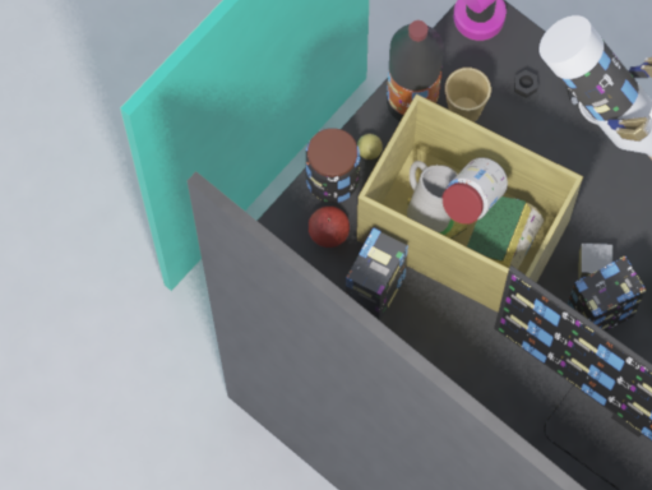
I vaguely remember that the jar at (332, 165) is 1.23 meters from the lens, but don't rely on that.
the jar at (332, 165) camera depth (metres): 3.72
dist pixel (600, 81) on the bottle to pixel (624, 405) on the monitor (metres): 0.52
